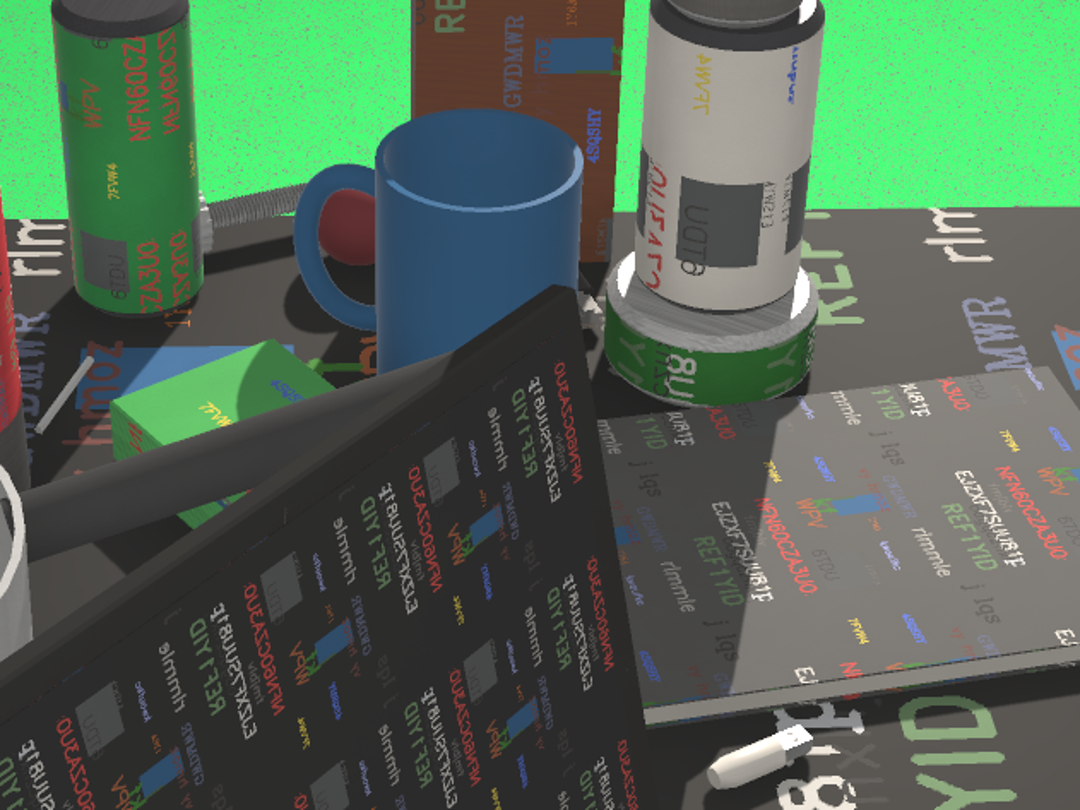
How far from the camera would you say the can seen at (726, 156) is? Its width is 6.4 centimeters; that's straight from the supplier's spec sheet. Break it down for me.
Actual size: about 6.4 cm (your figure)
Edge pixels: (642, 143), (809, 154)
Apparent size = sqrt((809 - 642)^2 + (154 - 143)^2) = 167 px
Focal length: about 2670 px
Depth = focal length * actual size / apparent size = 2670 * 6.4 / 167 = 102.3 cm
